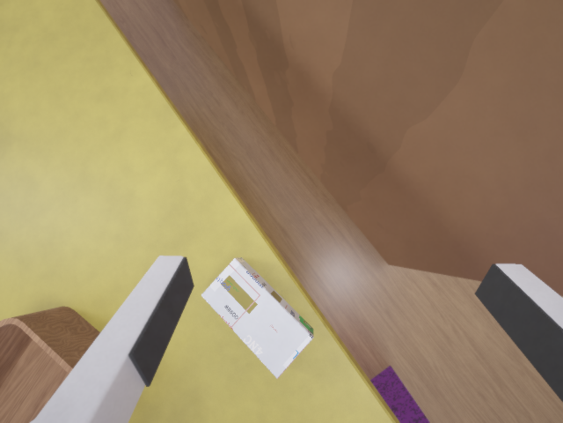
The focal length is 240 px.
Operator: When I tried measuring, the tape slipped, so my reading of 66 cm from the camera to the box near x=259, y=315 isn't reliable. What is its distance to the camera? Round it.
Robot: 20 cm
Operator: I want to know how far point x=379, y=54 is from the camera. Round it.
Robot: 28 cm
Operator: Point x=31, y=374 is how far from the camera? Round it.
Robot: 24 cm
